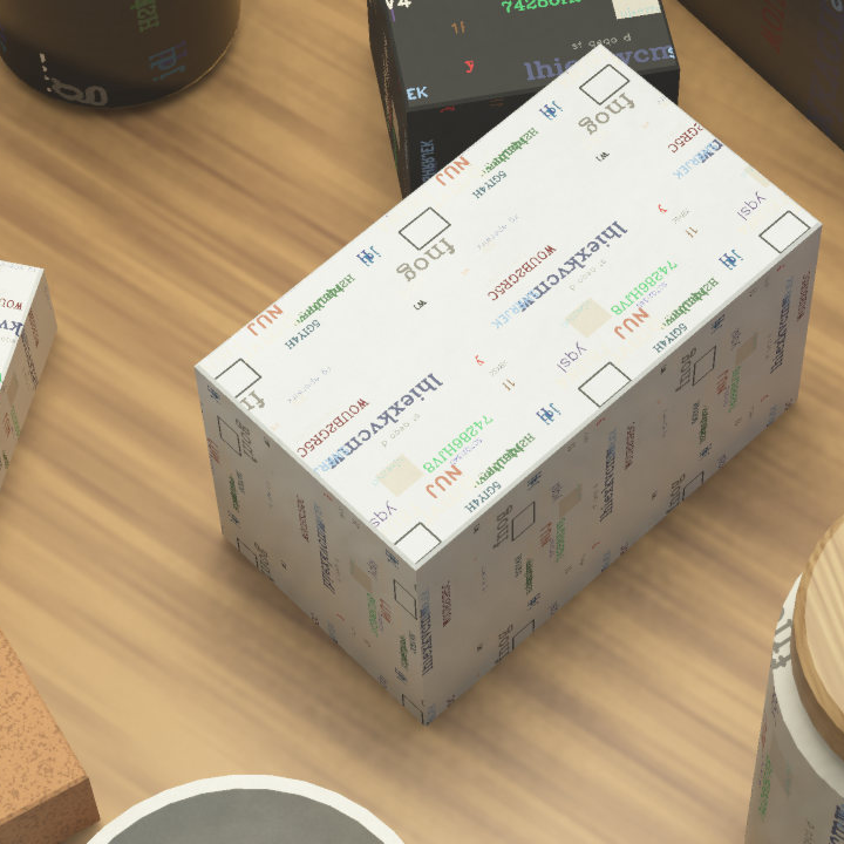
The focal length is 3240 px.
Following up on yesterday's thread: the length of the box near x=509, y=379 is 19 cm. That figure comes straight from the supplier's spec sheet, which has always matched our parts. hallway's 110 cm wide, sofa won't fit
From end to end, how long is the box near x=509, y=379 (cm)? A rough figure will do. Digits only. 19
